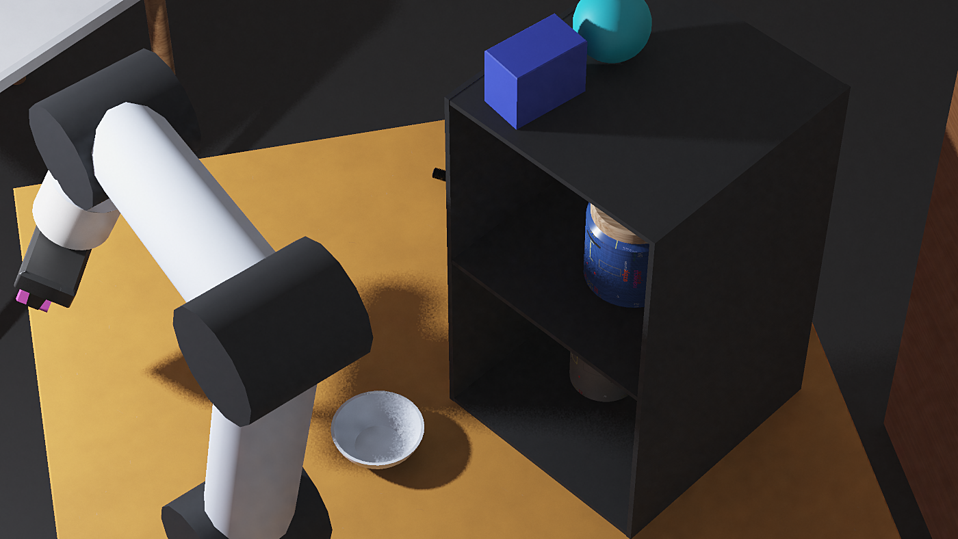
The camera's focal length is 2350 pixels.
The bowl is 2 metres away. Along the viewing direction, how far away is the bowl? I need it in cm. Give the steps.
Depth = 200.0 cm (from the question)
Answer: 200.0 cm
